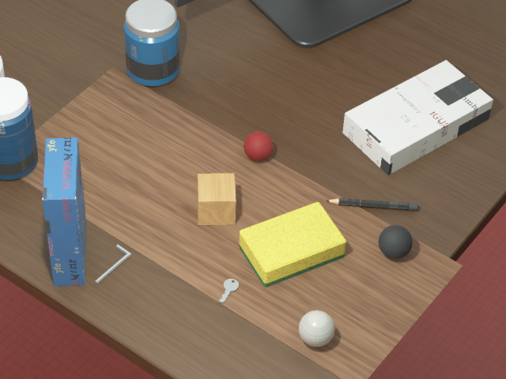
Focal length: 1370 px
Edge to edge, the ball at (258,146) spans 0.04 m.
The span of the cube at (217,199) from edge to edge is 0.05 m.
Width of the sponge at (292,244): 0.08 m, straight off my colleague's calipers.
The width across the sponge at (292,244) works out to 0.08 m.
